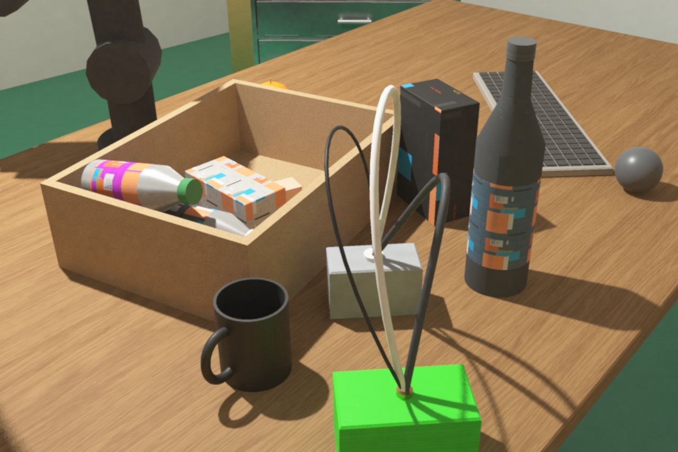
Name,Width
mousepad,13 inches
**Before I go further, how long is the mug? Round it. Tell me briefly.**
The longest visible dimension of the mug is 5 inches.

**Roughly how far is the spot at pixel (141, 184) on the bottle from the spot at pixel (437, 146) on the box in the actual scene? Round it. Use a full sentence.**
A straight line from the spot at pixel (141, 184) on the bottle to the spot at pixel (437, 146) on the box would be 15 inches long.

